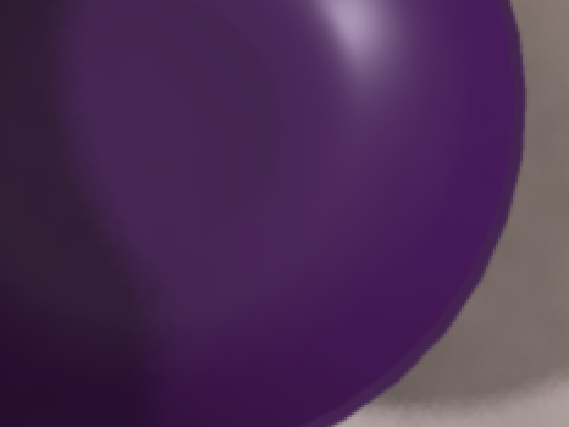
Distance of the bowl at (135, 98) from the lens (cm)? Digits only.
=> 27
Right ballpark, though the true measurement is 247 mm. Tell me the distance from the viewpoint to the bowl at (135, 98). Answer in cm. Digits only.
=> 24.7
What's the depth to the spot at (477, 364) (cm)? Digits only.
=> 25.5
